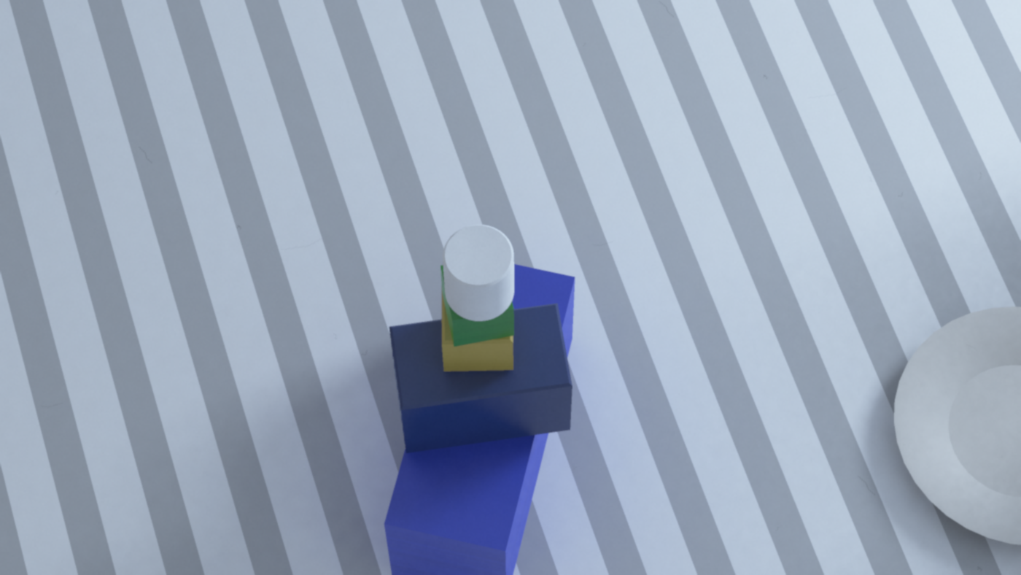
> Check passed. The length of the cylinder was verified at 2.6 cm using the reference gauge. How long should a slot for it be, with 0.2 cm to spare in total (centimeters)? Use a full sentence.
That comes to 2.8 cm.
